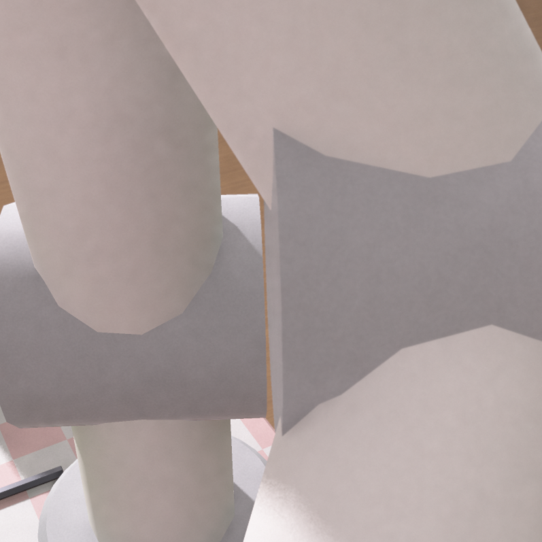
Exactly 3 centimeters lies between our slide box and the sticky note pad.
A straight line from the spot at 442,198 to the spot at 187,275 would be 13.2 centimeters long.
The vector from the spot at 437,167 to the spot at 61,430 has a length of 35.6 centimeters.
